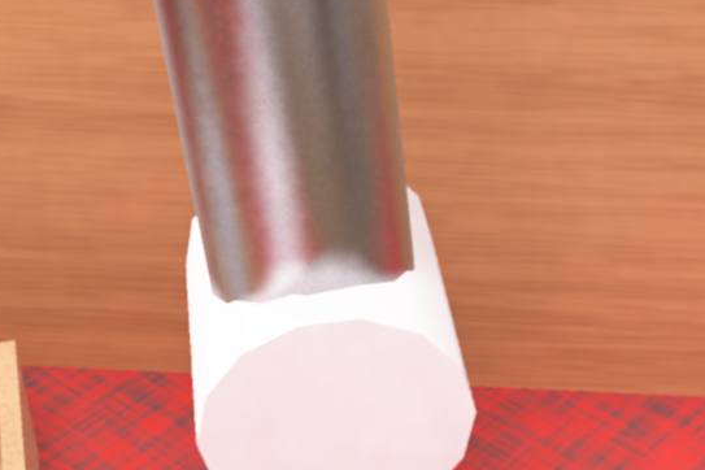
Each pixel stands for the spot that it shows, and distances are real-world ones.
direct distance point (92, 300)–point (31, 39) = 16.2cm
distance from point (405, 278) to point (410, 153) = 19.2cm
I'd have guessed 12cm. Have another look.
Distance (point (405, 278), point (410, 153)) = 19.2cm
